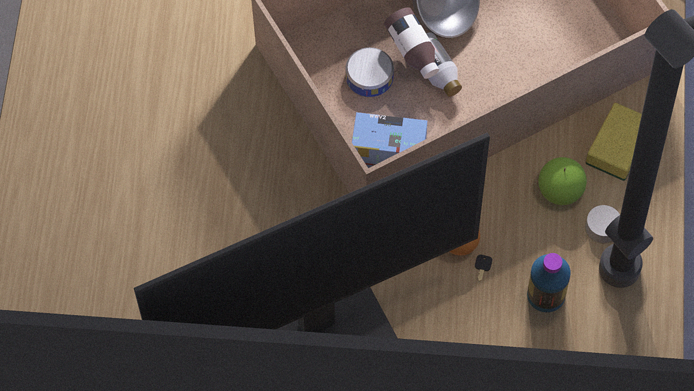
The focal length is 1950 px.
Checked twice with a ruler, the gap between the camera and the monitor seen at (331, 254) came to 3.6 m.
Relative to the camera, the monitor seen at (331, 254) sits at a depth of 3.6 m.
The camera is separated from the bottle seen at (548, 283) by 3.85 m.
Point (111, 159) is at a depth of 4.12 m.
